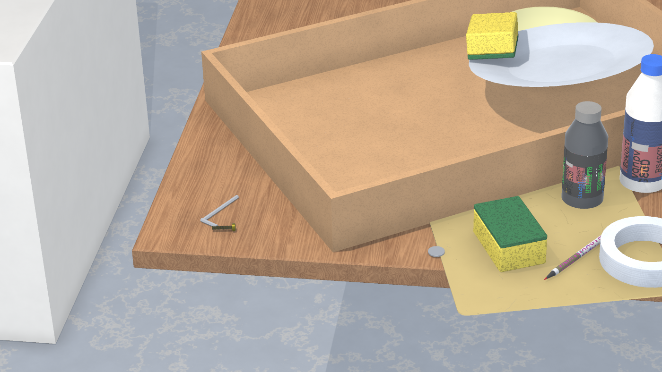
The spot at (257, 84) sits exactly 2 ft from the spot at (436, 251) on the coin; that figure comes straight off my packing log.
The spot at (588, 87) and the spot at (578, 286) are 2 ft apart.
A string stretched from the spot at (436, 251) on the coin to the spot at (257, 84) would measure 2 ft.
